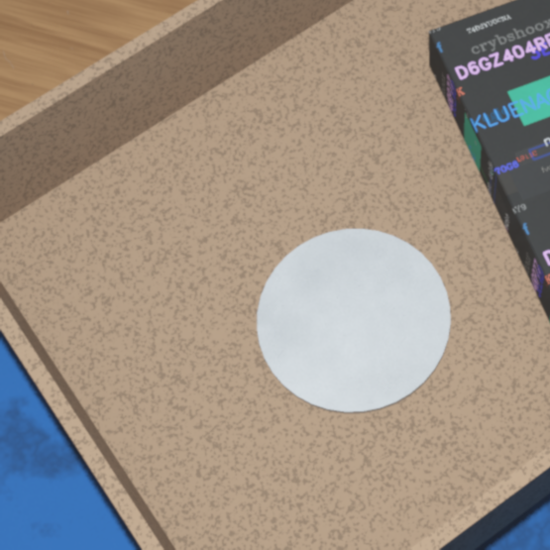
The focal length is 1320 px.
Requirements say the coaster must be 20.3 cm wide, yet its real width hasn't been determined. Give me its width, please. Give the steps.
Depth ≈ 68.7 cm
Edge pixels: (257, 321), (450, 321)
Size in pixels = 450 − 257 = 193 px
Actual size = depth × size in pixels / focal length = 68.7 × 193 / 1320 = 10.0 cm
